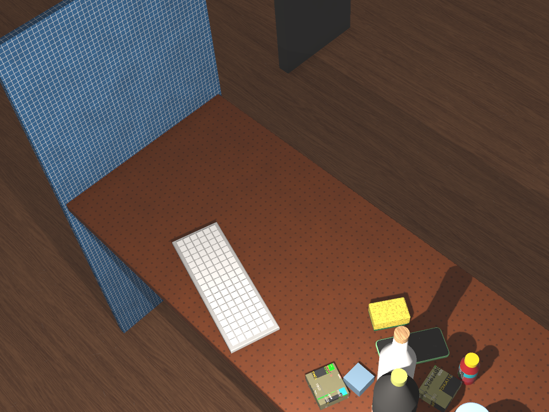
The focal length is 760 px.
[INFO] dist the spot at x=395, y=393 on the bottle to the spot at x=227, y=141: 1.01 m
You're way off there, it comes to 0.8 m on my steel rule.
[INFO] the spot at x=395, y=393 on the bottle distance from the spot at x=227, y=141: 0.8 m
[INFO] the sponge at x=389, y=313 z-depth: 1.42 m
